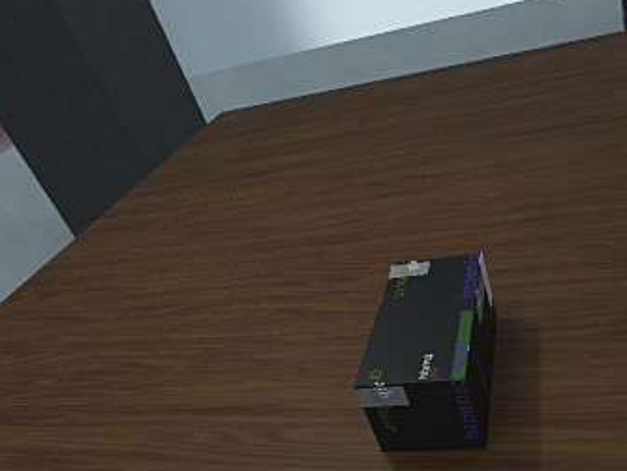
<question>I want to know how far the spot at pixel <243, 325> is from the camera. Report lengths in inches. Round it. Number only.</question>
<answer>26</answer>
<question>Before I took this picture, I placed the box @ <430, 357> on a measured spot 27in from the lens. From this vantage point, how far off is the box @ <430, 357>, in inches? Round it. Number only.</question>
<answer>27</answer>
